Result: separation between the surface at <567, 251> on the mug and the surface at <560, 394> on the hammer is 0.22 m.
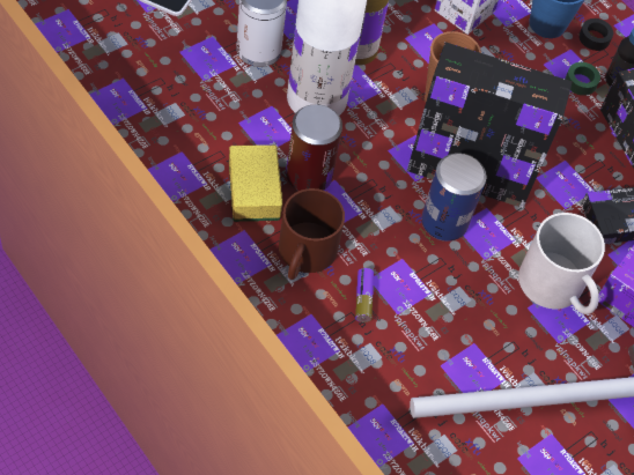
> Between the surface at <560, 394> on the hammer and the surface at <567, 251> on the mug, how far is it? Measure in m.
0.22 m
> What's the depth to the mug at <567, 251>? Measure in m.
1.64 m
